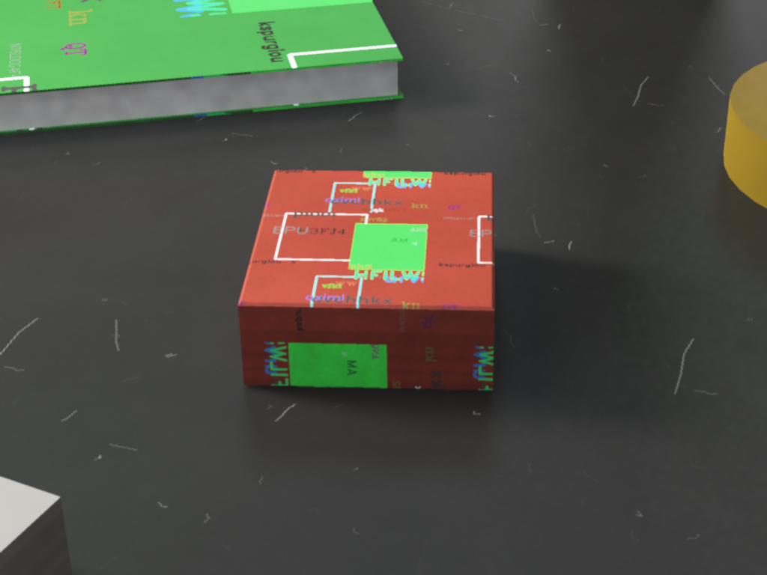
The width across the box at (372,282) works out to 7.1 cm.
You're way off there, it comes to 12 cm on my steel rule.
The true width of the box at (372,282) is 12 cm.
